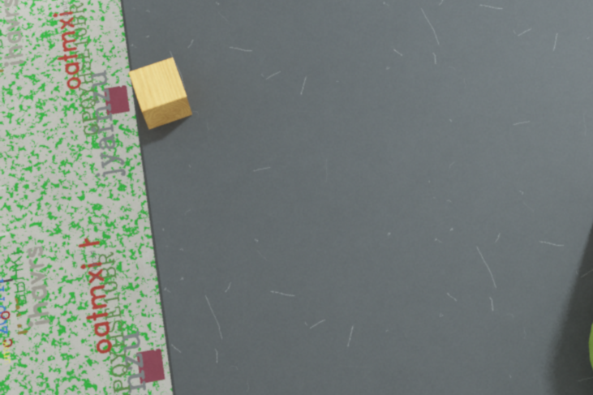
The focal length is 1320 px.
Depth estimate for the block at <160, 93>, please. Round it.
80 cm
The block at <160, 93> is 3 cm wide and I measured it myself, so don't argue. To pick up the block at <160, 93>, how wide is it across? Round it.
3 cm
